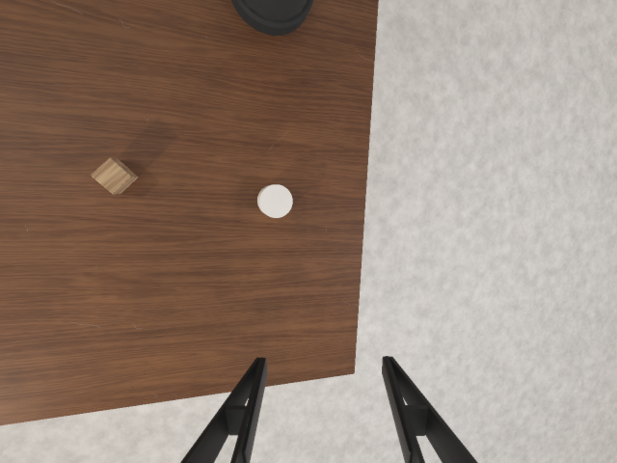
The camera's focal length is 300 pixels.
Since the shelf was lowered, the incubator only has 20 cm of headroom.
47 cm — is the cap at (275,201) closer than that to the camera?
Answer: Yes
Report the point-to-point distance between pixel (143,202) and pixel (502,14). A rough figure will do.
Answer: 194 cm
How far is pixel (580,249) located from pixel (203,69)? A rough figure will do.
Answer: 242 cm
